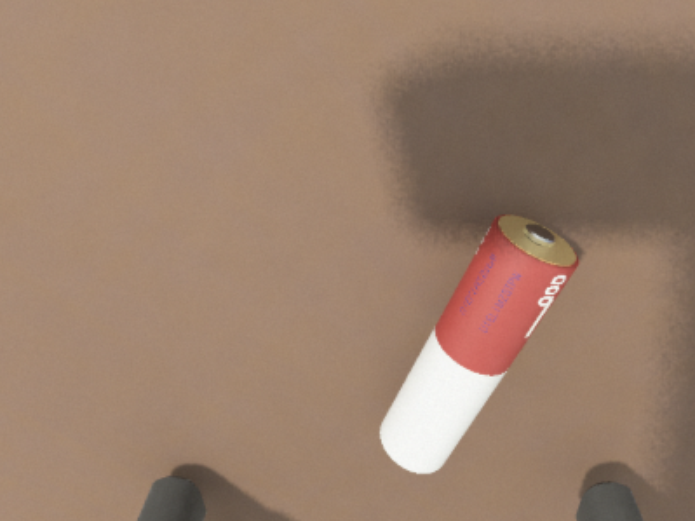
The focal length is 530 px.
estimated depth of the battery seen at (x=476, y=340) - 8.2 centimetres
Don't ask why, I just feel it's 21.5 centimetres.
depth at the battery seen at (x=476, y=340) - 8.2 centimetres
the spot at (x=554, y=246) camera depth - 7.8 centimetres
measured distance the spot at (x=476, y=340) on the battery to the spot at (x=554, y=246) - 1.9 centimetres
